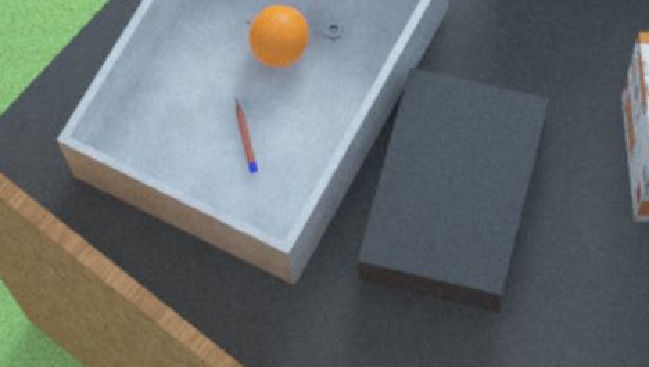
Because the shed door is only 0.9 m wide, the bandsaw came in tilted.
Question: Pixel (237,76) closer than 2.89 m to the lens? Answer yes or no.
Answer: Yes.

